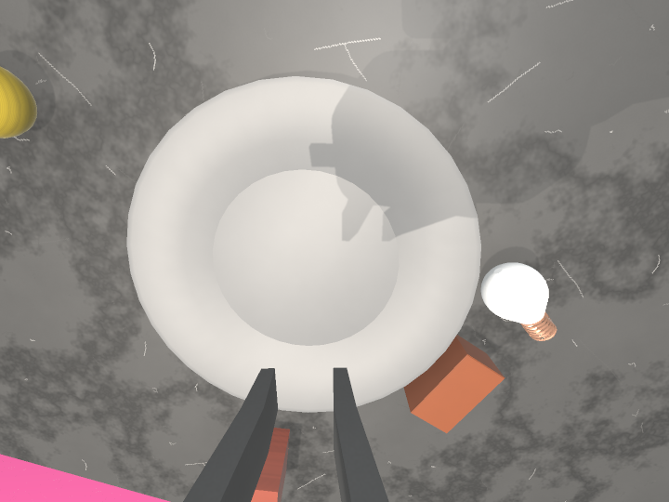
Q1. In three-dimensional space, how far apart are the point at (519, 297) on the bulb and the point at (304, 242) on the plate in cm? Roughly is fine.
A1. 14

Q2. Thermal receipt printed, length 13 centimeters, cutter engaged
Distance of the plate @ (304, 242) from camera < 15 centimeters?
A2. nope

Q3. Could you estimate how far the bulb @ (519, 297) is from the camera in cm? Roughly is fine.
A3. 17

